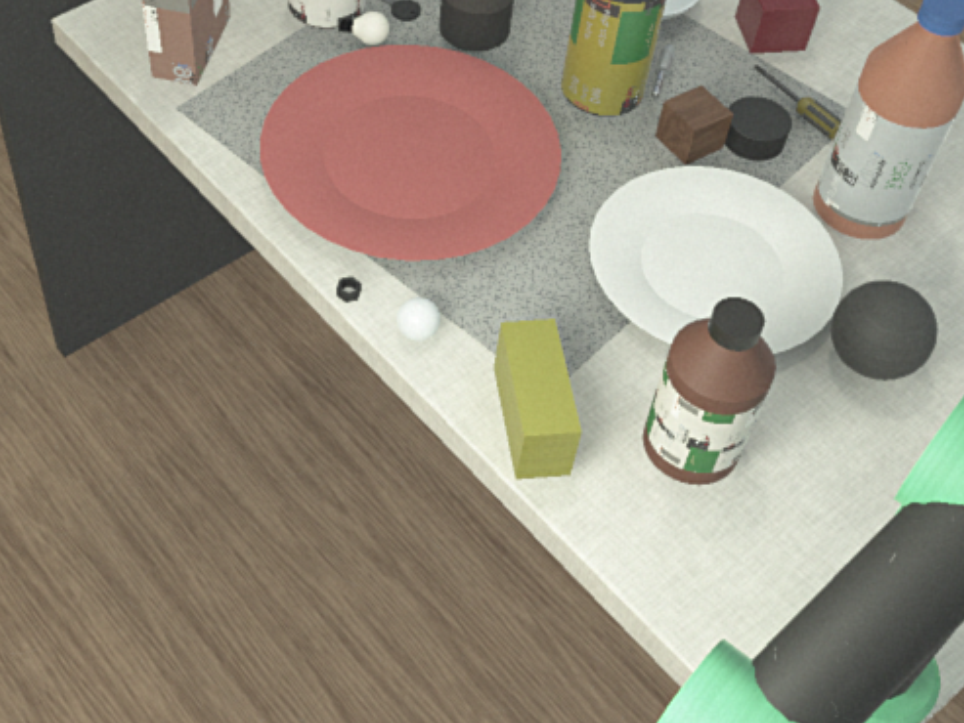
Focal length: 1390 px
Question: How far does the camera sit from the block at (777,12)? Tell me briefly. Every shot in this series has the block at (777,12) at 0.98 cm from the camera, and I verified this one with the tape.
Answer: Roughly 111.2 cm. The 0.98 cm figure must have the wrong number or unit.

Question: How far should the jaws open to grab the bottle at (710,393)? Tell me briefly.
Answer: Maybe 6 cm.

